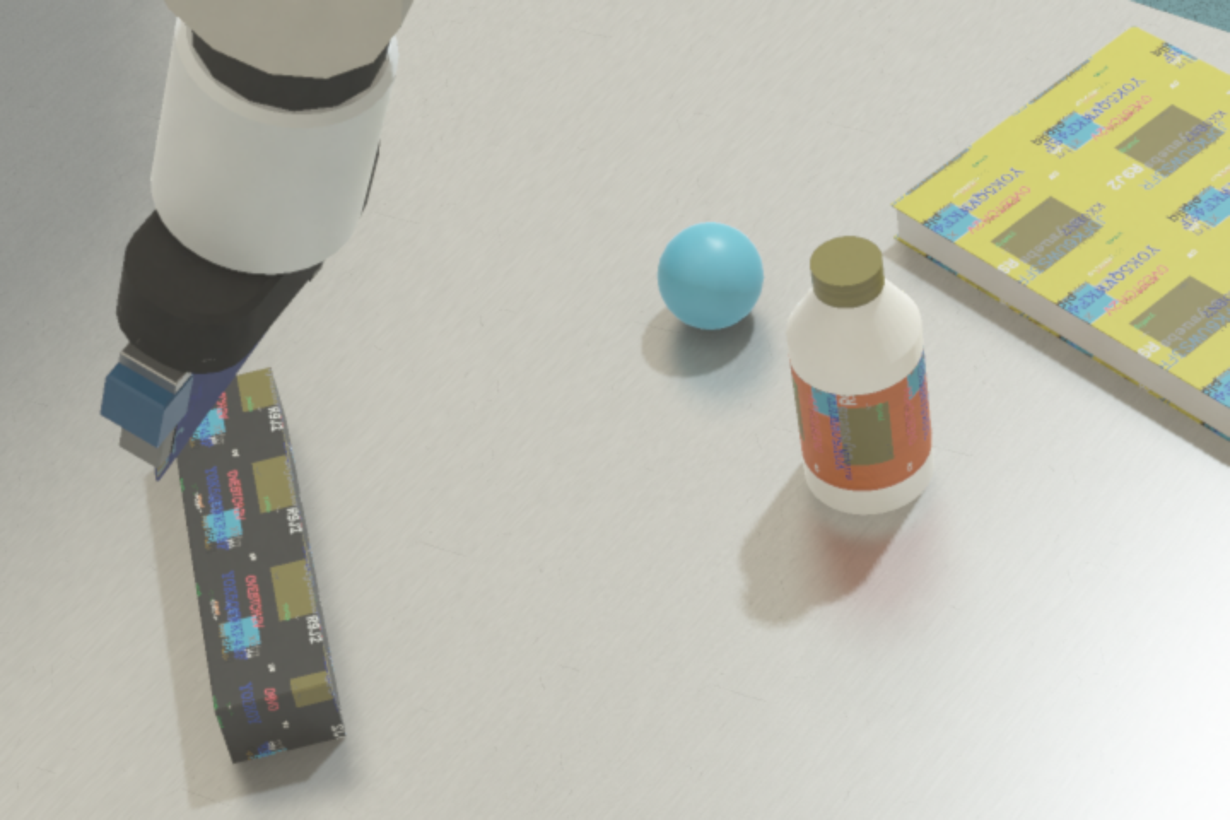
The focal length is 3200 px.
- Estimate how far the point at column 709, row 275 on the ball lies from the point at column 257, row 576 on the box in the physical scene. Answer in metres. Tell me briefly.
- Straight line: 0.25 meters.
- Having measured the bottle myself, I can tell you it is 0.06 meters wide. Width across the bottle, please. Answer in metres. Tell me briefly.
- 0.06 meters
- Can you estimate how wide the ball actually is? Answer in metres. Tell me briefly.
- 0.05 meters wide.
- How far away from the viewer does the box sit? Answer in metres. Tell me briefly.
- Depth: 1.49 meters.
